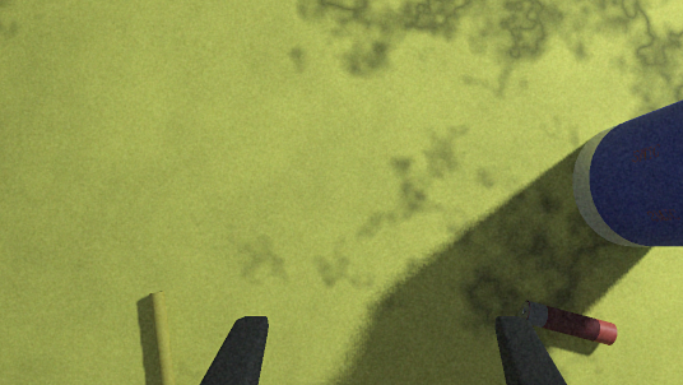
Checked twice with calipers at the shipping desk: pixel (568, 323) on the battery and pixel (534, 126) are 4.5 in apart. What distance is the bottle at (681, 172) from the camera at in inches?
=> The depth is 9 in.
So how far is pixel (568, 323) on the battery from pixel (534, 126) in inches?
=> It comes to 4.5 in.
